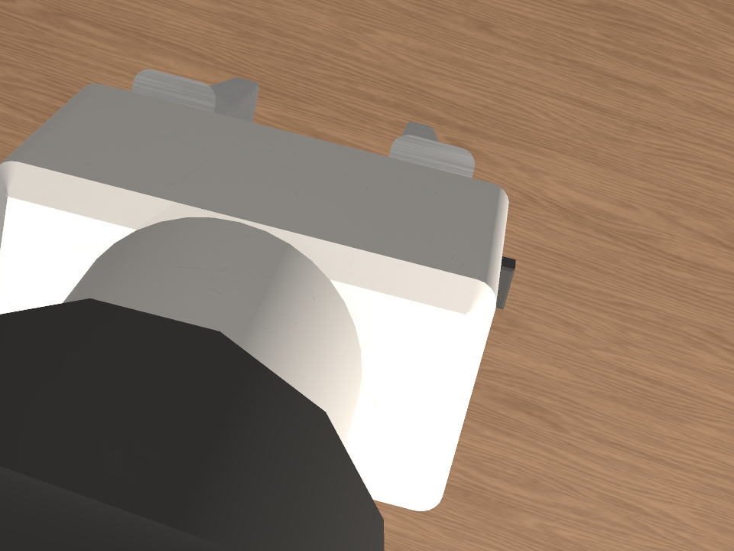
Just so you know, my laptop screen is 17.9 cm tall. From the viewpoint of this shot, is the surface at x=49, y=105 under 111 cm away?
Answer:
No.
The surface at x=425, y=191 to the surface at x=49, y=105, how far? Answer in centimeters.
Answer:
110.7 cm.
